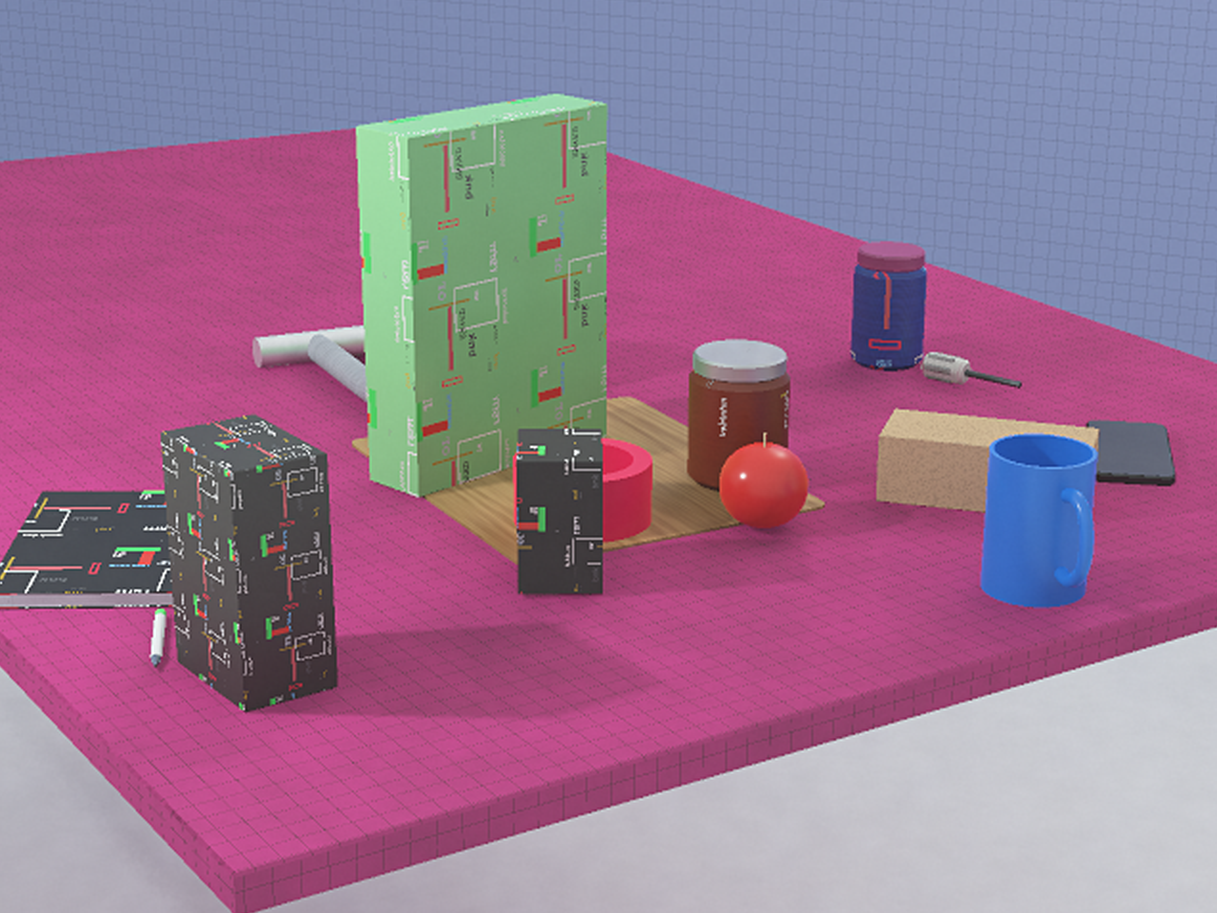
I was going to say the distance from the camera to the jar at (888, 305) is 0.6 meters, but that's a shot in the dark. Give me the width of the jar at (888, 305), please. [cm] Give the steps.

Depth ≈ 209.8 cm
Edges: (854, 304), (925, 308)
Size in pixels = √((925 − 854)² + (308 − 304)²) = 71 px
Focal length ≈ 2280 px
Physical size = depth × size in pixels ÷ focal length = 209.8 × 71 ÷ 2280 = 6.5 cm
